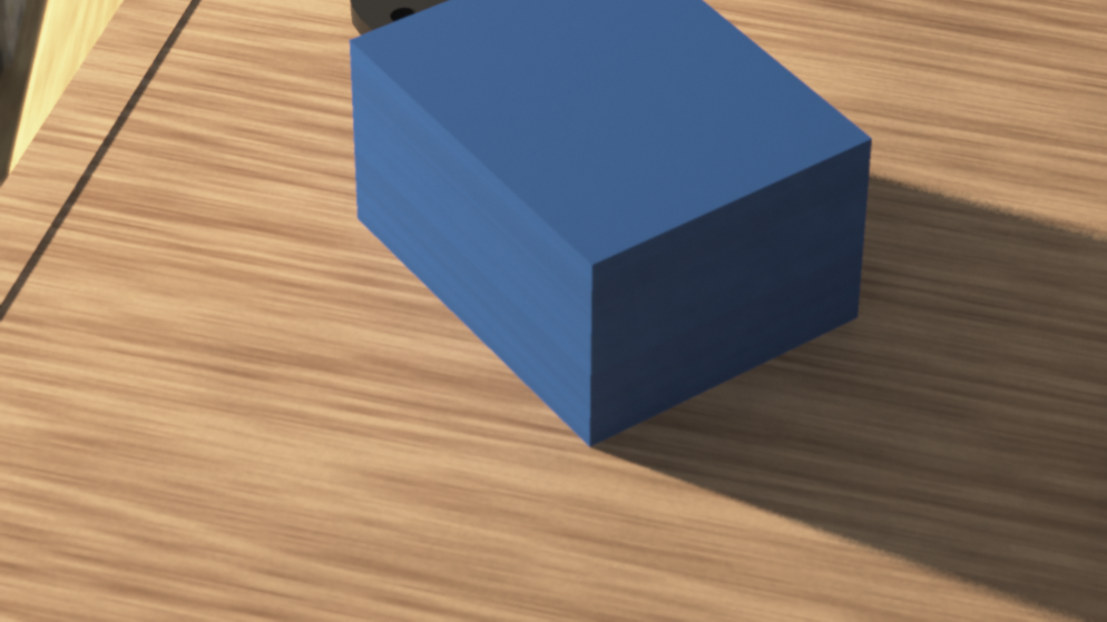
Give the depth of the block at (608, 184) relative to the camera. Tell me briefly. It's 407 mm away.
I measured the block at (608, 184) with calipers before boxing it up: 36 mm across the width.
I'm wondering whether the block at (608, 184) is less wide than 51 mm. Yep
